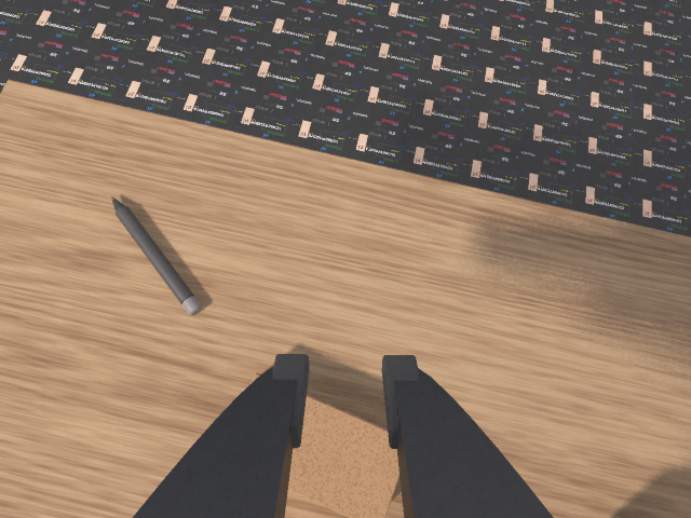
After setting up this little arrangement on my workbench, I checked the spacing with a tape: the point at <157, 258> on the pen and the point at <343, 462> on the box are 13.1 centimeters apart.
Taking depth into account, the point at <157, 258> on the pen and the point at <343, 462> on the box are 13.1 centimeters apart.
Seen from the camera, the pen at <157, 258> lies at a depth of 20.9 centimeters.
